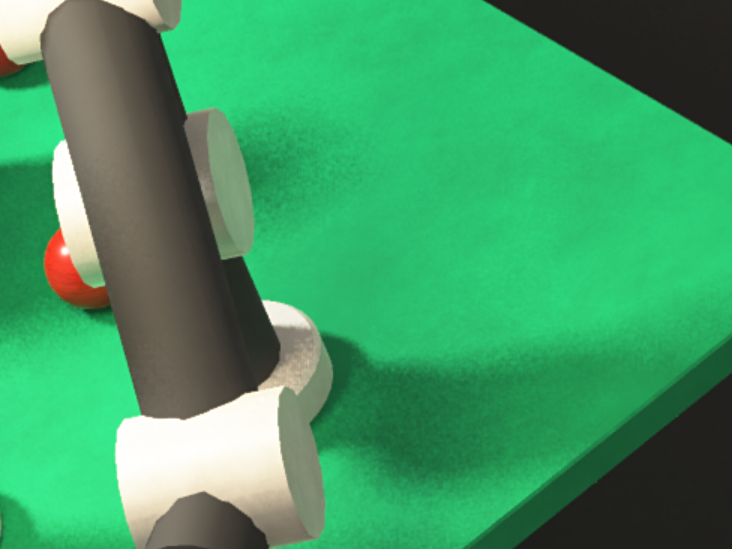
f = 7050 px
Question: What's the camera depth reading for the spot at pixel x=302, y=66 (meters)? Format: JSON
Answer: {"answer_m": 5.1}

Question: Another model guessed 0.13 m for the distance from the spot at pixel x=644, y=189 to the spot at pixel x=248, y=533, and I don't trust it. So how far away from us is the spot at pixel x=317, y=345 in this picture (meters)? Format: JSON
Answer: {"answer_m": 4.82}

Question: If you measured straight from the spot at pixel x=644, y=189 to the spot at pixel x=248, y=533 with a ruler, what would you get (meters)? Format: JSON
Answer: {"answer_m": 0.53}

